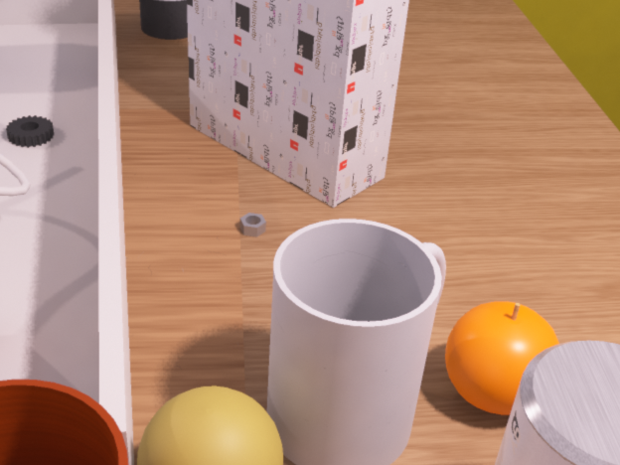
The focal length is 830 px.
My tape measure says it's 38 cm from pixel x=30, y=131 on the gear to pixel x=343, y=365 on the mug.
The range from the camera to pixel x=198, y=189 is 61.1 cm.
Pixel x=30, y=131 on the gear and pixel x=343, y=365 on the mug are 38 cm apart.
